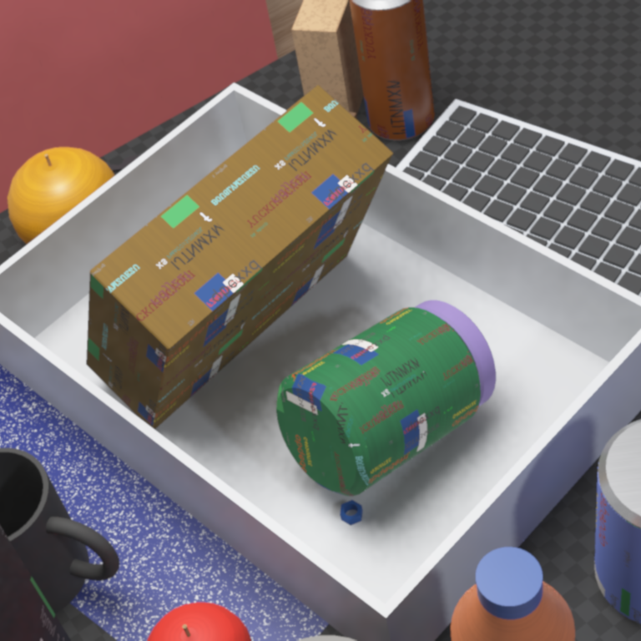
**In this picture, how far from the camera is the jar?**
About 30.3 inches.

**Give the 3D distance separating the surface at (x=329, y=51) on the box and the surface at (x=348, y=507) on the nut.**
About 14.4 inches.

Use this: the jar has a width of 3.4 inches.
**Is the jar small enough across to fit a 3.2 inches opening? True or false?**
False.

